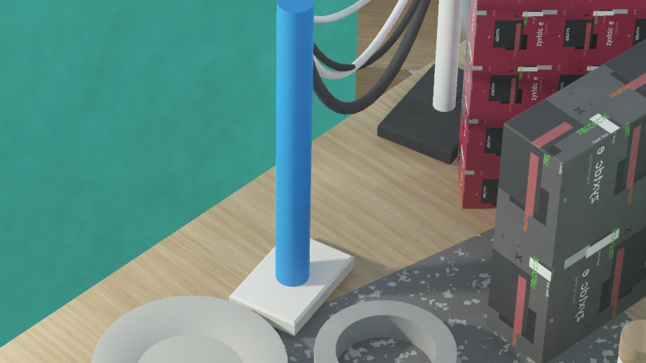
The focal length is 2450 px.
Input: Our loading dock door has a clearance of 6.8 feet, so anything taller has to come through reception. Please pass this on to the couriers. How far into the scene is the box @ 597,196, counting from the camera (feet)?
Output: 5.9 feet.
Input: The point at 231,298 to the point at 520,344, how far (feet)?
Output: 0.7 feet.
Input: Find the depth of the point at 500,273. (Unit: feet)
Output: 6.1 feet.
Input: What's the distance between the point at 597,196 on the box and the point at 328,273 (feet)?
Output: 0.8 feet.
